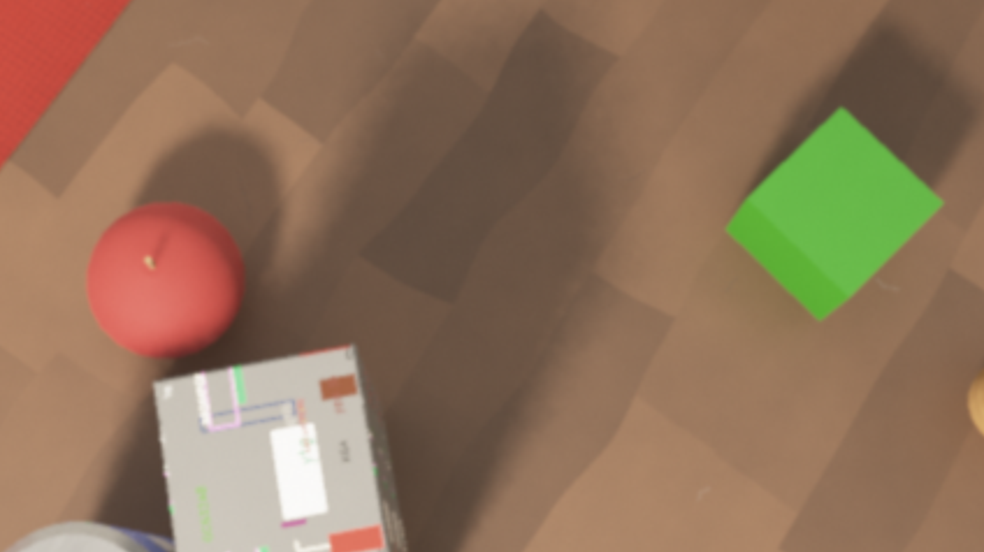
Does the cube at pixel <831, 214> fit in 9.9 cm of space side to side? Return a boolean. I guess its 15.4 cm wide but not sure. True
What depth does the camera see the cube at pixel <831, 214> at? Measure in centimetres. 61.3
